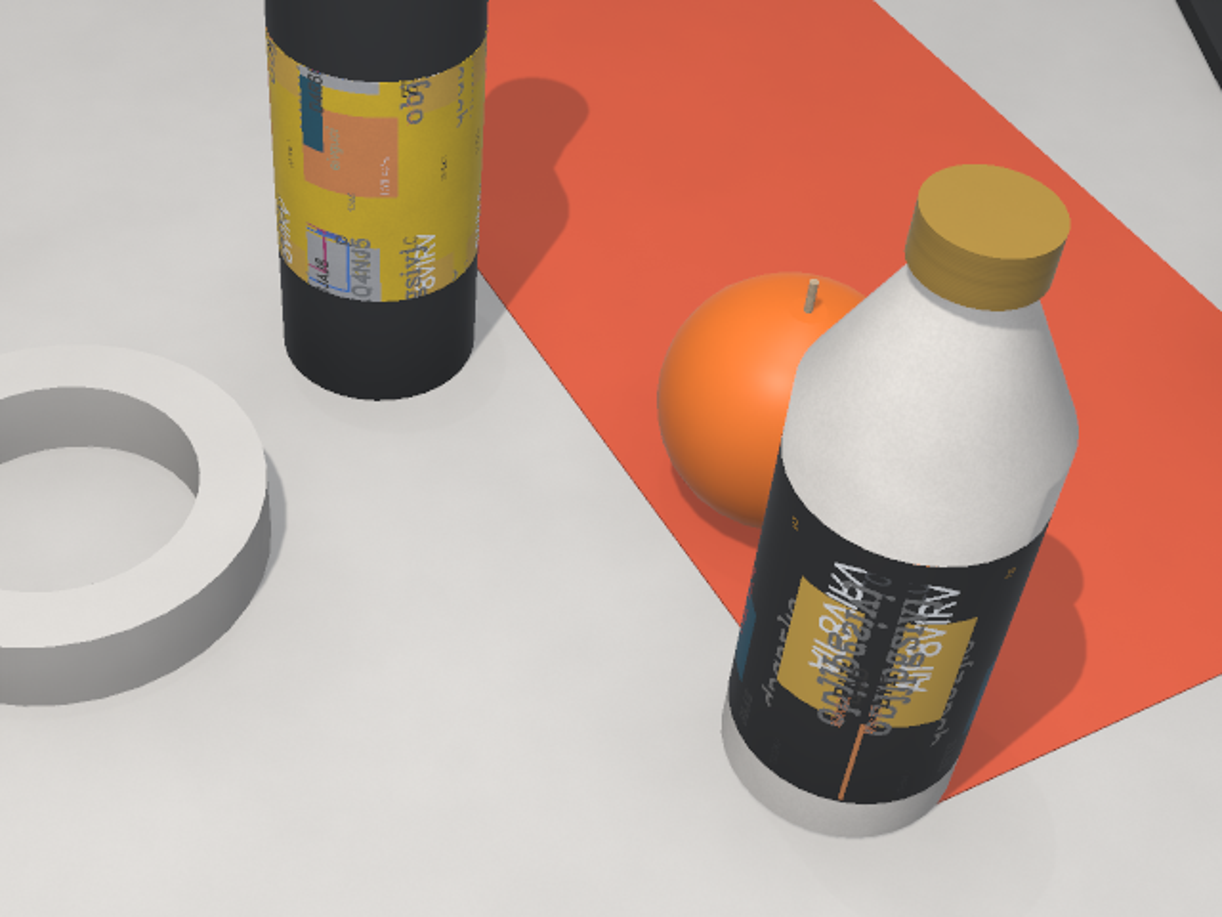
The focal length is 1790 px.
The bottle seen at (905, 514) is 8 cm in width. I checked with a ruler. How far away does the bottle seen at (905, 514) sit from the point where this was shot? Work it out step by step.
Physical span = 8.0 cm (from the question)
Edge pixels: (780, 450), (1037, 547)
Apparent span = √((1037 - 780)² + (547 - 450)²) = 275 px
Depth = focal length × physical span / apparent span = 1790 × 8.0 / 275 = 52.1 cm
